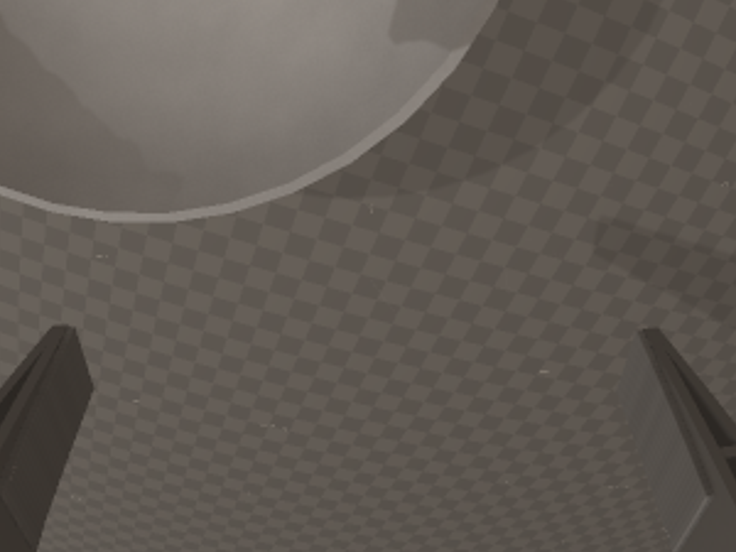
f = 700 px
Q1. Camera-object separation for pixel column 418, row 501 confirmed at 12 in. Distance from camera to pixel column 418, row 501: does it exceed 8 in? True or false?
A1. true

